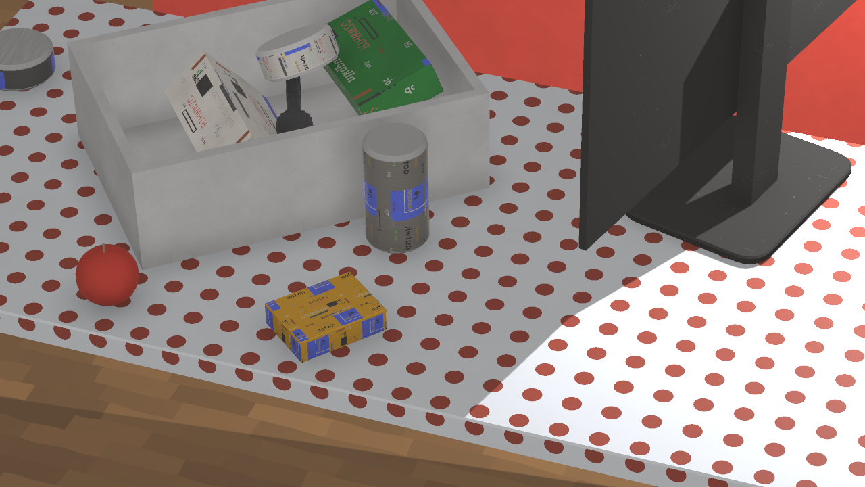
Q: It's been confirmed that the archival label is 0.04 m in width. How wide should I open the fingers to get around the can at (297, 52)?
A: 0.08 m
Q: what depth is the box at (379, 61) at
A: 2.64 m
